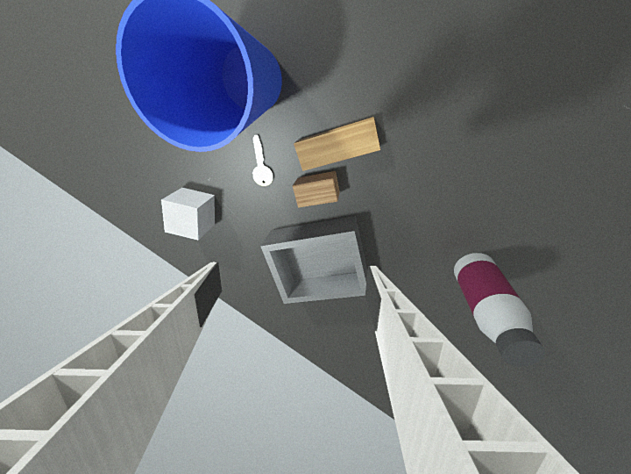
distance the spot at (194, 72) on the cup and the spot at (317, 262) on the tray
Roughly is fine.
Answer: 23 cm
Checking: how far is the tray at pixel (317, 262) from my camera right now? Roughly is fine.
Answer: 35 cm
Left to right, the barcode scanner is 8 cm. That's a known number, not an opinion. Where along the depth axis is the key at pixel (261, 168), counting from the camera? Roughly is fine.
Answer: 30 cm
